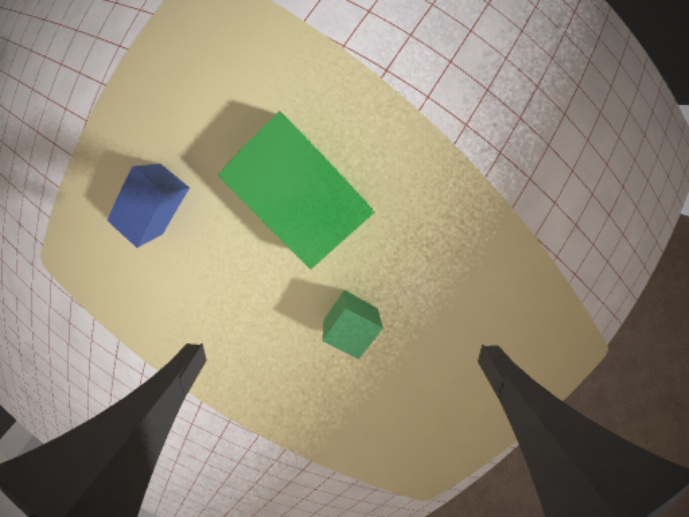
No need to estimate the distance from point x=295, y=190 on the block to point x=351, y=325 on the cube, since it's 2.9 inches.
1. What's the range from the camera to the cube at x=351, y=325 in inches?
6.4
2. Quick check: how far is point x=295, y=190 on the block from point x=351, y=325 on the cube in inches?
2.9
